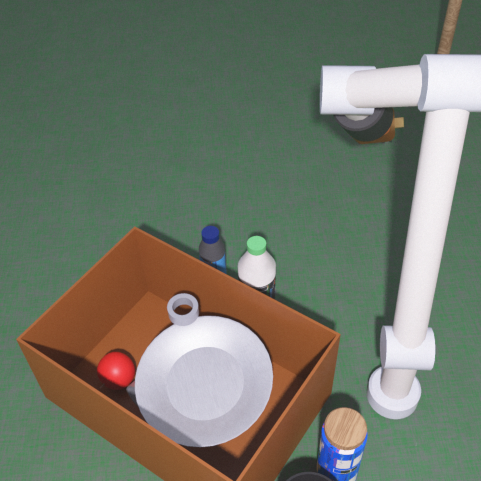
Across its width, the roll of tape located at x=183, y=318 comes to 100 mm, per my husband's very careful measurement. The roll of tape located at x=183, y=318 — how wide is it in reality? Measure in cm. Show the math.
Actual size ≈ 10.0 cm, as given
Answer: 10.0 cm
